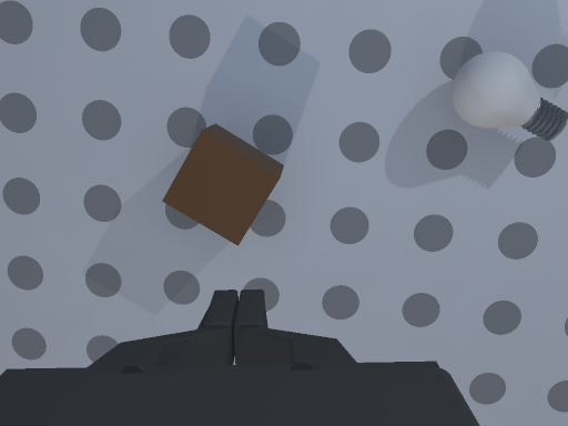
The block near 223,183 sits 25.2 cm from the camera.
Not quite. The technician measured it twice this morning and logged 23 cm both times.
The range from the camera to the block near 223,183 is 23 cm.
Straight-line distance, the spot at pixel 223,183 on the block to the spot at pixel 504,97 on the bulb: 12.5 cm.
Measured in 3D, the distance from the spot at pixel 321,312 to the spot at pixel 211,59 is 14.3 cm.
